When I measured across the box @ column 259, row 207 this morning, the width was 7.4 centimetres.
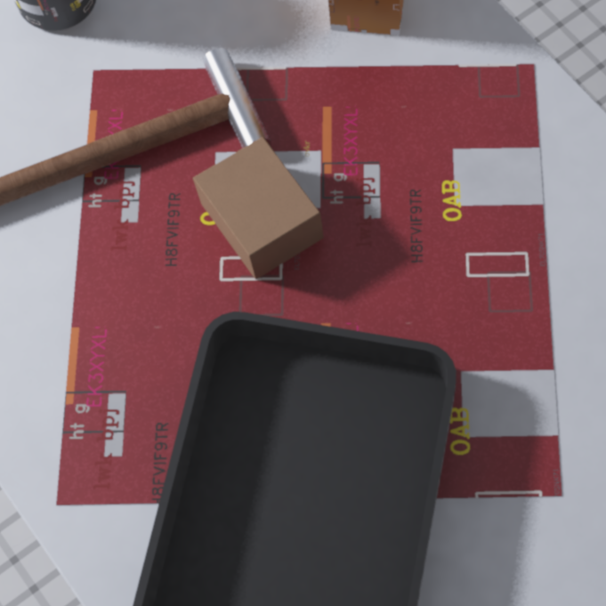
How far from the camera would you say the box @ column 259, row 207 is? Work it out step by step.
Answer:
Real span ≈ 7.4 cm (given)
Edge pixels: (222, 233), (295, 181)
Span in pixels = √((295 - 222)² + (233 - 181)²) = 90 px
Focal length ≈ 1220 px
Depth = focal length × real span / span in pixels = 1220 × 7.4 / 90 = 100.3 cm
